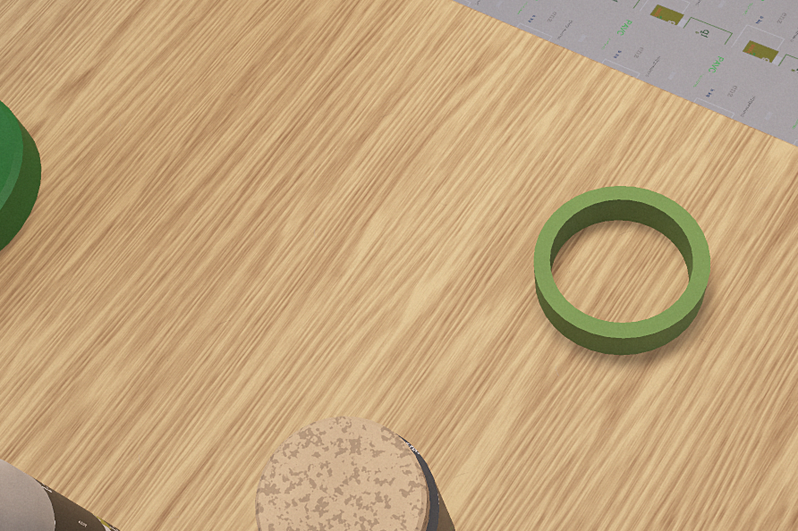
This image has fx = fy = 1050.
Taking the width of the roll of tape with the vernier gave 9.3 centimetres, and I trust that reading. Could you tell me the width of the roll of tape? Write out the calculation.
Physical span = 9.3 cm, as given
There's nothing to calculate: the width is 9.3 cm.
